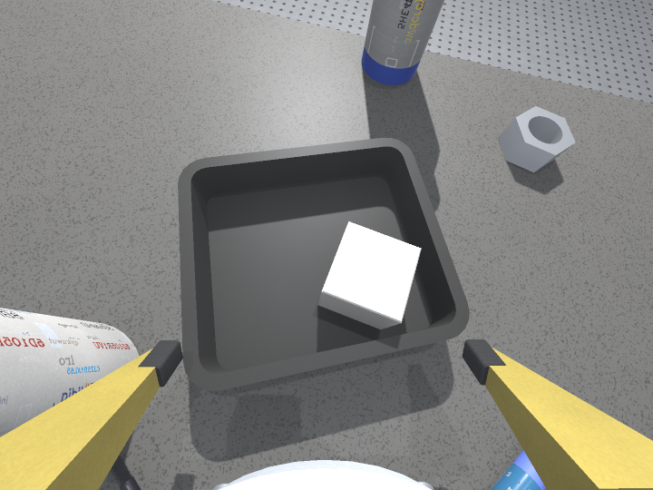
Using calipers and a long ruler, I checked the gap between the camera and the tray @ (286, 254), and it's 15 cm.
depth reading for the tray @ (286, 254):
15 cm.
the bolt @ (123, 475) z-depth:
11 cm.
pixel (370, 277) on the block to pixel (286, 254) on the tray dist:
5 cm.
